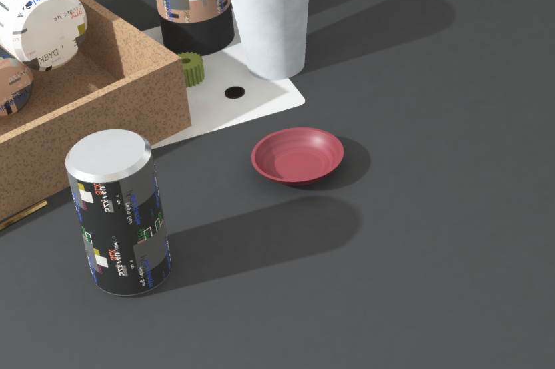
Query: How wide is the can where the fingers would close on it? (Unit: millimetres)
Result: approximately 64mm
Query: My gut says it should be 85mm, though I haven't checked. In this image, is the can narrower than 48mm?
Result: no
